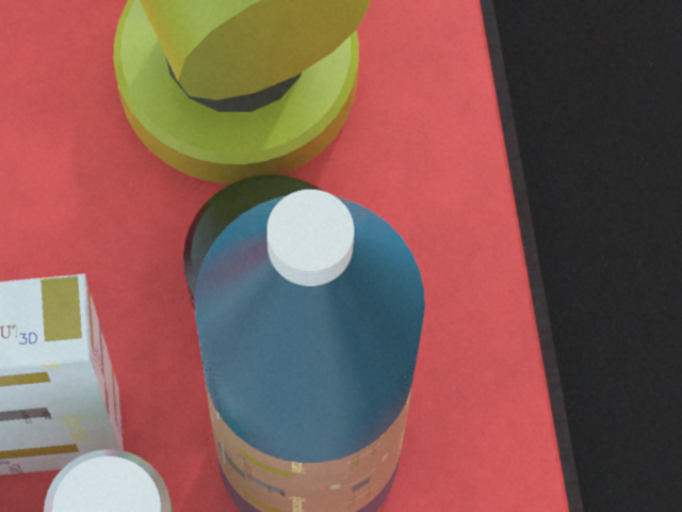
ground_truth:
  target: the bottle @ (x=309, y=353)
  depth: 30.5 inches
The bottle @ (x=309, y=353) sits 30.5 inches from the camera.
